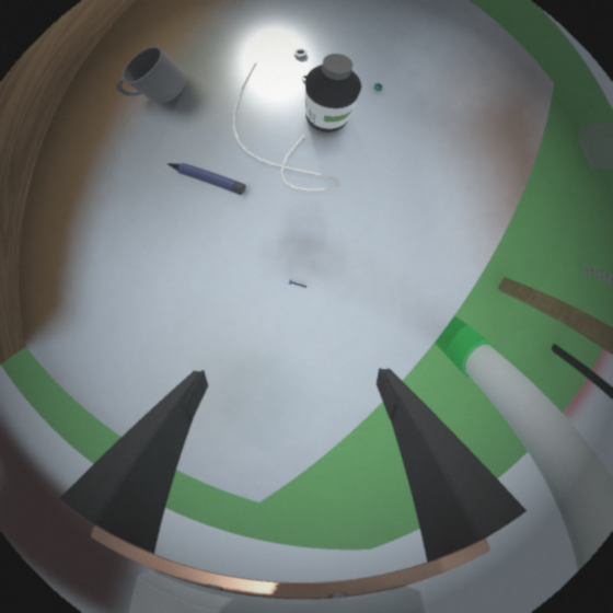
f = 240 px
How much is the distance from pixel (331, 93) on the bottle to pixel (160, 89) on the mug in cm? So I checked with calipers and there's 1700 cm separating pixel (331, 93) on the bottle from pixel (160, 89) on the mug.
Roughly 27.5 cm. The 1700 cm figure must have the wrong number or unit.
